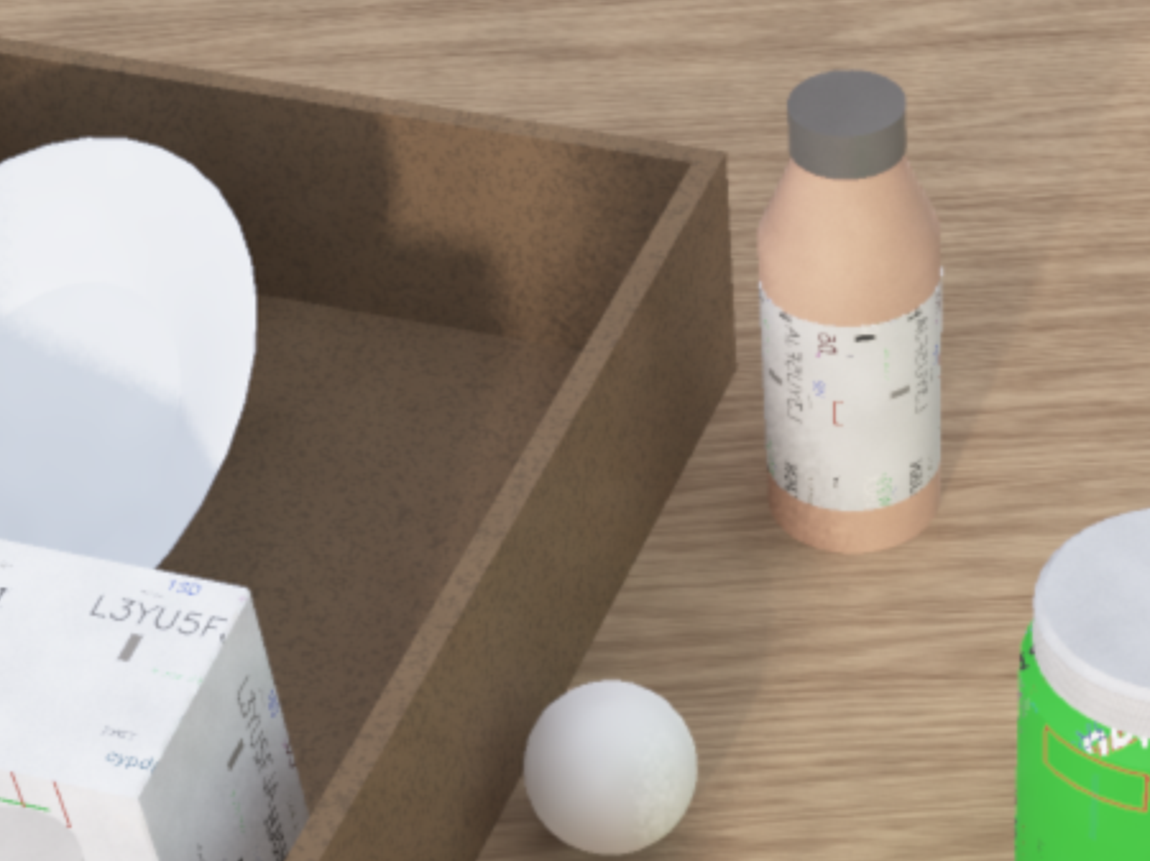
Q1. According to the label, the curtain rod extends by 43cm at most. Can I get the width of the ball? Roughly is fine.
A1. Measured across, the ball comes to 4cm.

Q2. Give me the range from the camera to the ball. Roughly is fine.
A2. The scene depth at the ball is 82cm.

